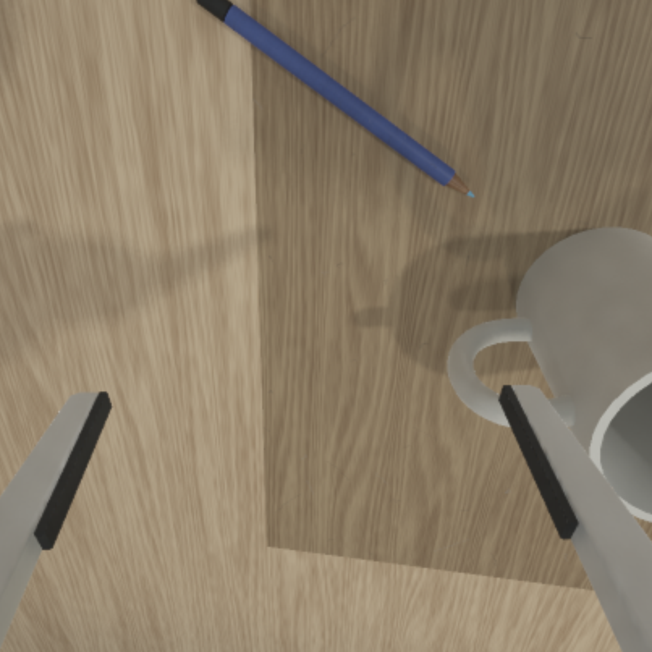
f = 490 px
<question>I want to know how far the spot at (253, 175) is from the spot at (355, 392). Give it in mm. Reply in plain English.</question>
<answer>A string stretched from the spot at (253, 175) to the spot at (355, 392) would measure 126 millimetres.</answer>
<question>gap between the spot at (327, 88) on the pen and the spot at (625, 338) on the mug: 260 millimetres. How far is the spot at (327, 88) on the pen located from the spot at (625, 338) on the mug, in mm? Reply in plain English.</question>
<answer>The Euclidean distance from the spot at (327, 88) on the pen to the spot at (625, 338) on the mug measures 260 millimetres.</answer>
